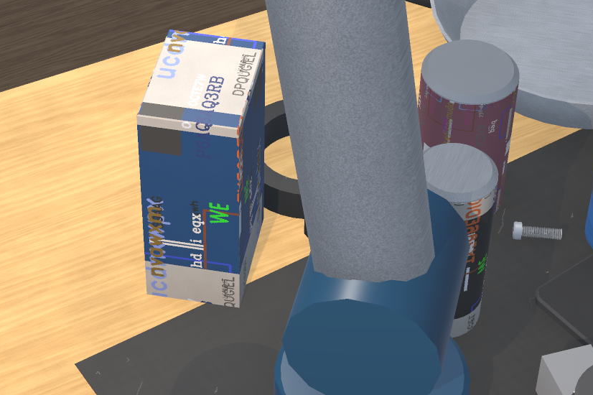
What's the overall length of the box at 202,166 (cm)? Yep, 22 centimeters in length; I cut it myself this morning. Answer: 22cm
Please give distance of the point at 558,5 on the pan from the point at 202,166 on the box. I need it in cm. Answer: 53.8cm
